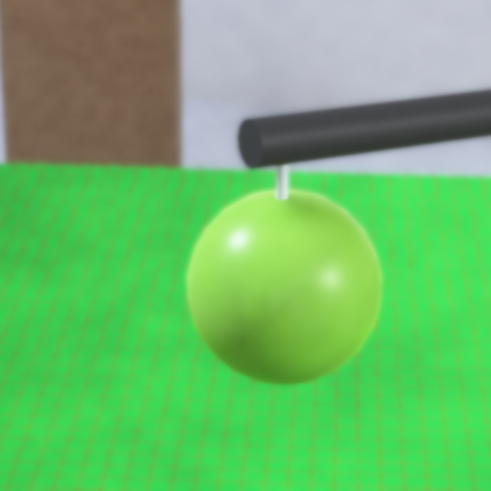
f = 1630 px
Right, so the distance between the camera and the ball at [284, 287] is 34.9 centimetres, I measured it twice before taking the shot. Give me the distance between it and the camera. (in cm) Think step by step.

Depth ≈ 34.9 cm (as stated)
Answer: 34.9 cm
